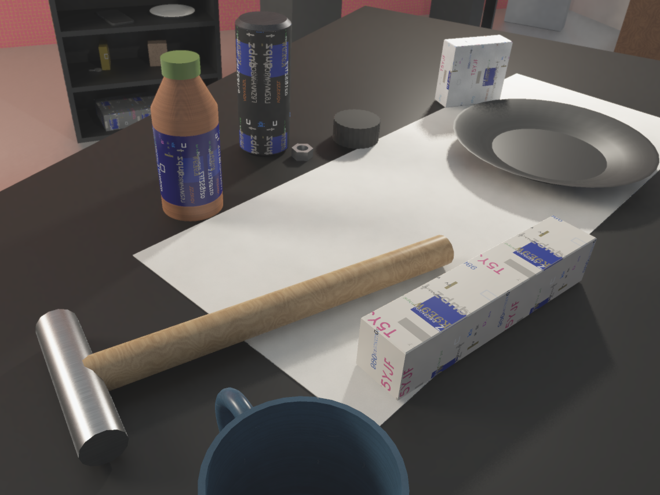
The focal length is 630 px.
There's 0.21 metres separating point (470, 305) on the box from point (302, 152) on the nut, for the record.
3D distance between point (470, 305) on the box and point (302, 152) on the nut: 0.21 metres
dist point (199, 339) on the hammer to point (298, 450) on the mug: 0.084 metres
